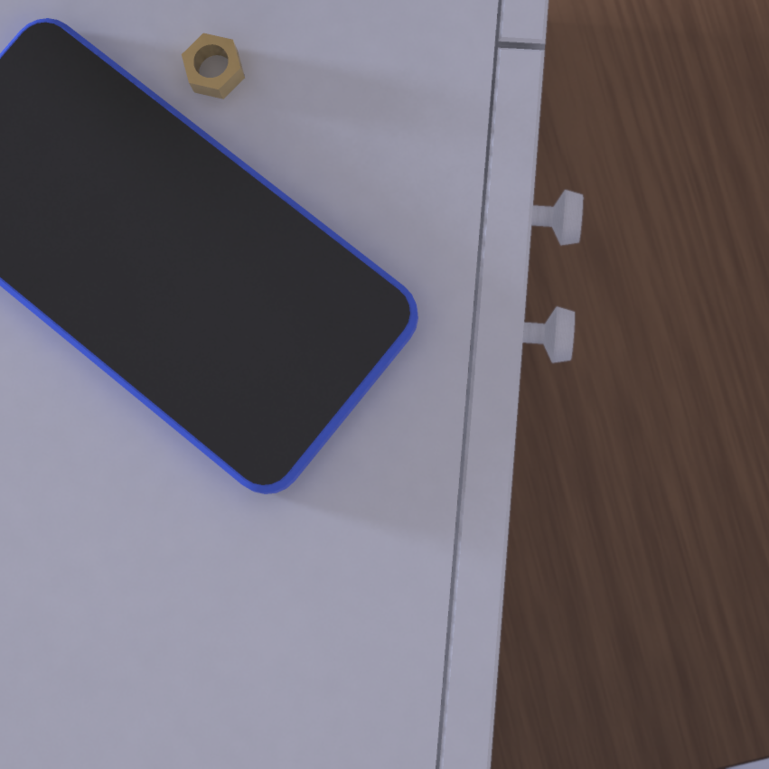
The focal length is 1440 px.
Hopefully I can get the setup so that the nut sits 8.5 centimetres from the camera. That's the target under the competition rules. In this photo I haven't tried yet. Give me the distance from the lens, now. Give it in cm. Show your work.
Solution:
Actual size ≈ 1.6 cm
Edge pixels: (186, 73), (239, 58)
Size in the image = √((239 - 186)² + (73 - 58)²) = 55 px
Depth = focal length × actual size / size in the image = 1440 × 1.6 / 55 = 41.9 cm
